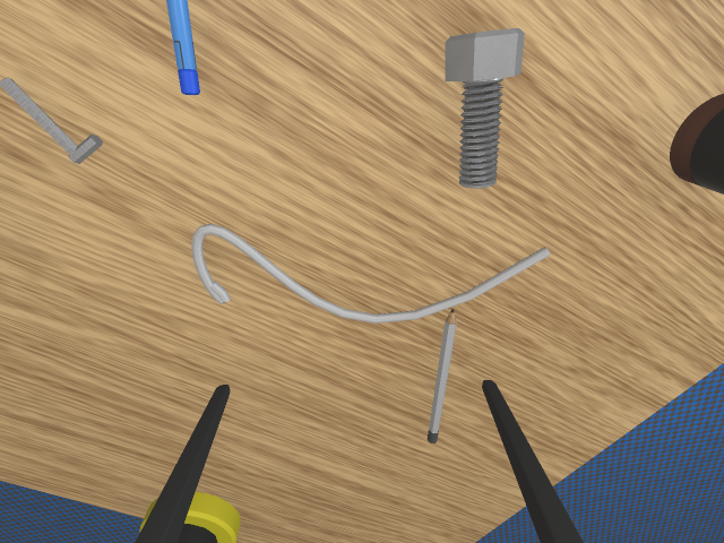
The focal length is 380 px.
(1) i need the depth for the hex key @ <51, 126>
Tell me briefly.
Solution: About 7.6 inches from the camera.
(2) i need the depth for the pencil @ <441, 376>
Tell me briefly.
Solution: Maybe 11.1 inches.
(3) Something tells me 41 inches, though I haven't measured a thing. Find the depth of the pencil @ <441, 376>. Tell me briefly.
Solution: 11.1 inches or so.
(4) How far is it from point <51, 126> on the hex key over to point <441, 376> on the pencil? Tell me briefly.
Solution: Estimated: 11.1 inches.
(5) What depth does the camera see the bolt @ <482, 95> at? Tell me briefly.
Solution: I'd say 7 inches.
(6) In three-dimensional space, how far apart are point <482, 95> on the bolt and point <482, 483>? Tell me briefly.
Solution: Estimated: 13.6 inches.
